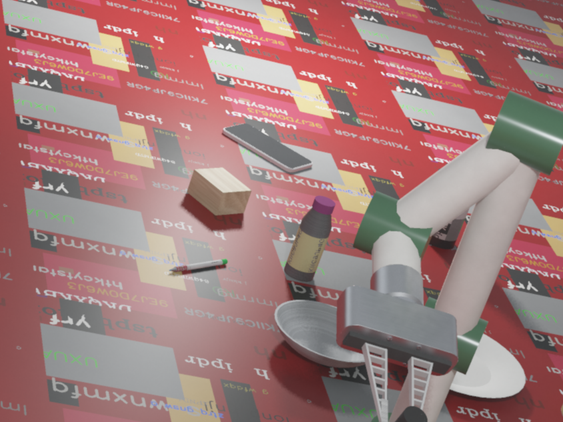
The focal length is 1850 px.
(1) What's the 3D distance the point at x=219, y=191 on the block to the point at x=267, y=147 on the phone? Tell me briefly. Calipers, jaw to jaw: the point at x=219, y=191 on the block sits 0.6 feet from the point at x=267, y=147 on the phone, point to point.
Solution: According to the information above, 0.6 feet.
